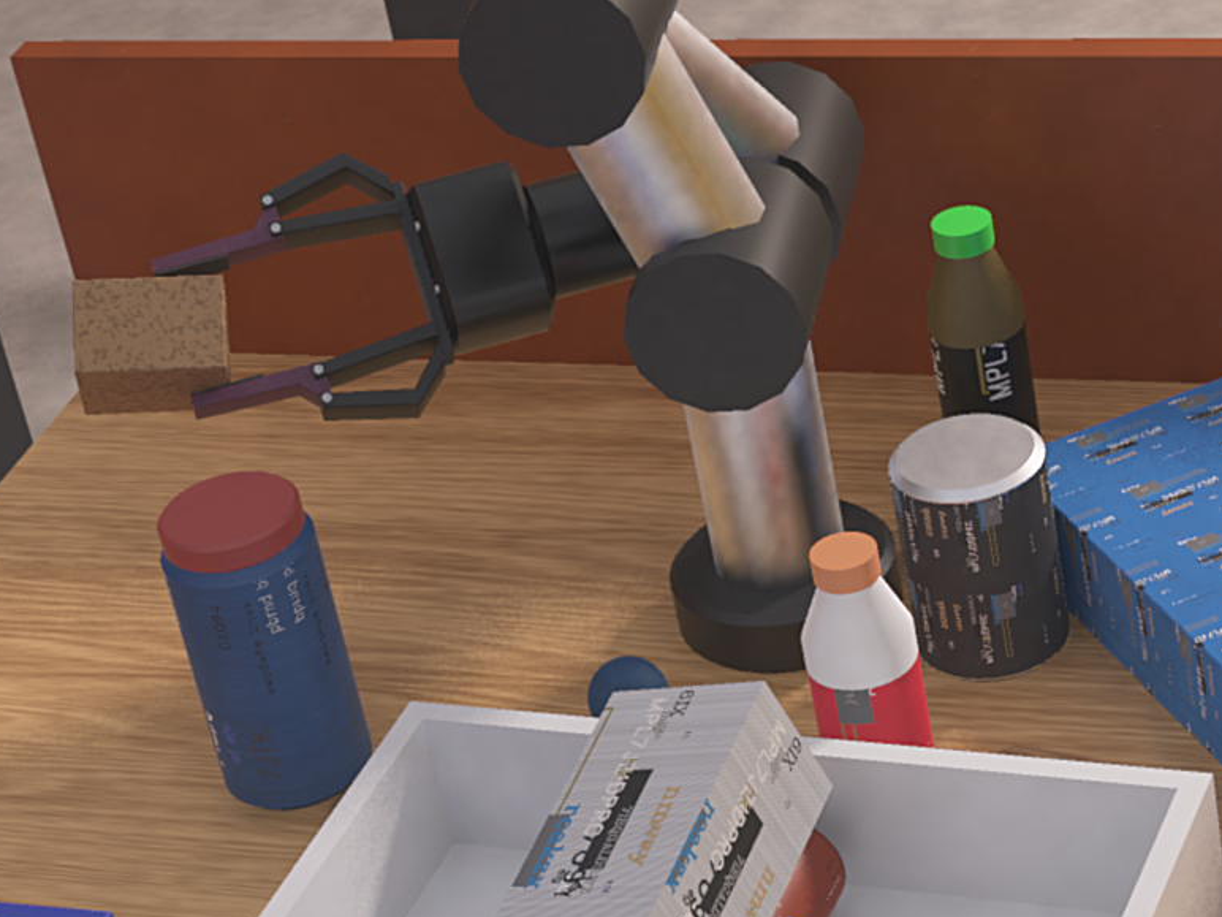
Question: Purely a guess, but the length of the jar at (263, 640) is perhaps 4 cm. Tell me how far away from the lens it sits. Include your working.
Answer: Physical size: about 16.4 cm
Edges: (217, 475), (311, 804)
Apparent size = sqrt((311 - 217)^2 + (804 - 475)^2) = 342 px
Focal length: about 3800 px
Depth = focal length * physical size / apparent size = 3800 * 16.4 / 342 = 182.2 cm
